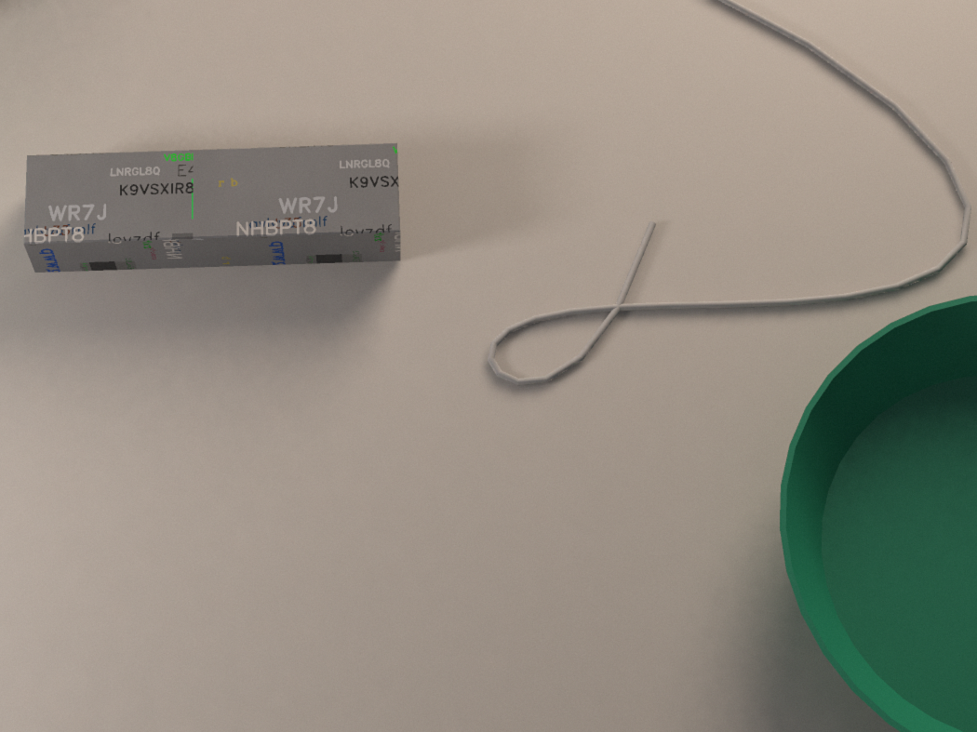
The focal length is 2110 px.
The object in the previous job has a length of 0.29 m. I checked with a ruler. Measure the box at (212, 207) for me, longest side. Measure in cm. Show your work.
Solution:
Depth ≈ 106.5 cm
Edges: (25, 213), (398, 201)
Size in the image = √((398 - 25)² + (213 - 201)²) = 373 px
True size = depth × size in the image / focal length = 106.5 × 373 / 2110 = 18.8 cm
